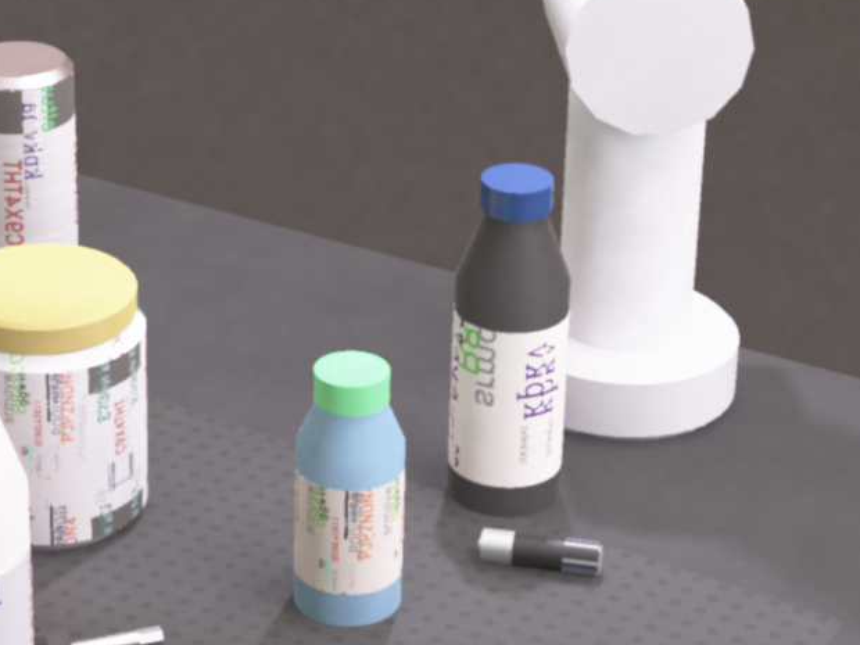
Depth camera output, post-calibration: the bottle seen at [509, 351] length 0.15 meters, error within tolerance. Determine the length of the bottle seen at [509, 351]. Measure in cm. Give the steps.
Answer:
Physical size = 15.0 cm (as stated)
Answer: 15.0 cm
